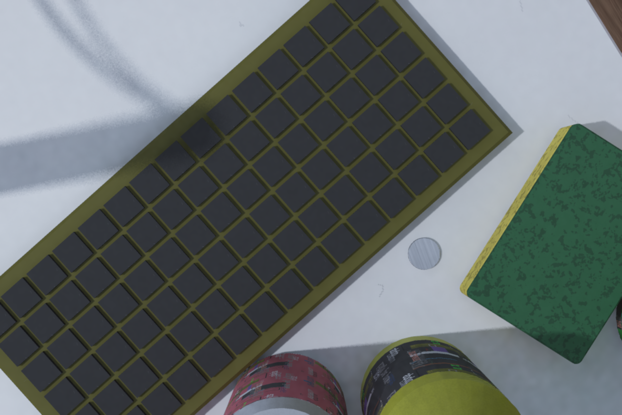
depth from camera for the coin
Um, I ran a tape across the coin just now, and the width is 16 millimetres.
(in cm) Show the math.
Actual size: about 1.6 cm (your figure)
Edges: (407, 253), (440, 253)
Size in pixels = 440 - 407 = 33 px
Focal length: about 920 px
Distance from the camera = focal length * actual size / size in pixels = 920 * 1.6 / 33 = 44.6 cm
